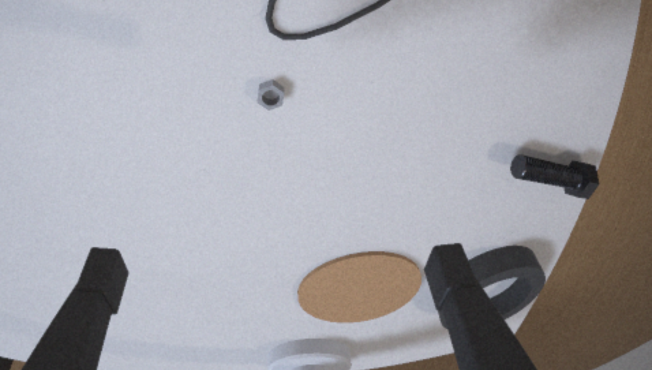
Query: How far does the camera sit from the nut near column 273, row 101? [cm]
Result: 19.6 centimetres
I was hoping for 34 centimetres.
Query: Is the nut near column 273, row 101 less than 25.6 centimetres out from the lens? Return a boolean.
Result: true
